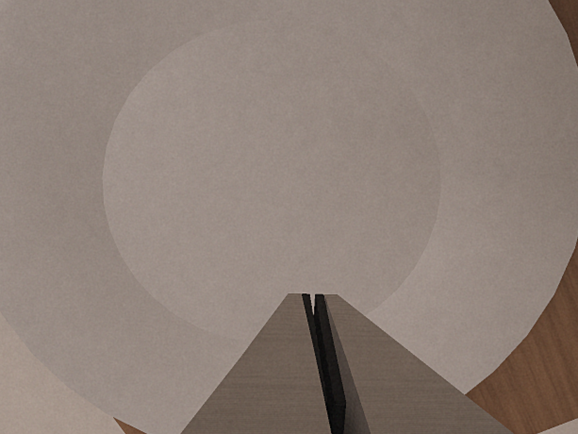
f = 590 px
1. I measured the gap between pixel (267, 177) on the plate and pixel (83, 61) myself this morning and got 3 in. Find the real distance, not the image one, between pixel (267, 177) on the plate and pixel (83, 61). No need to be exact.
I get 3 in.
